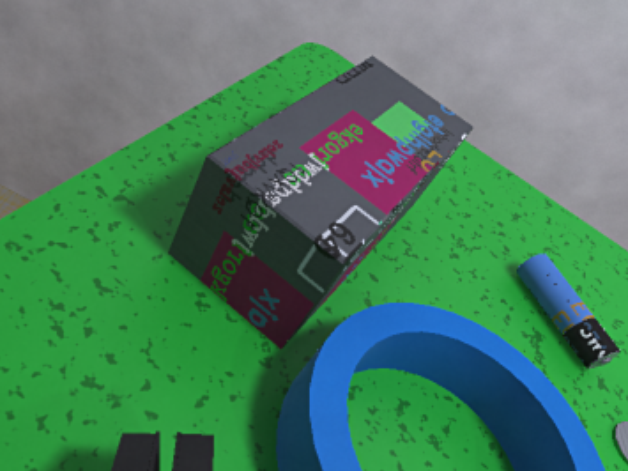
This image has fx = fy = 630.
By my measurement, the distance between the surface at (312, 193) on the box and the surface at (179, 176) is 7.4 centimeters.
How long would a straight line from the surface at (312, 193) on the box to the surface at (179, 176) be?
7.4 centimeters.
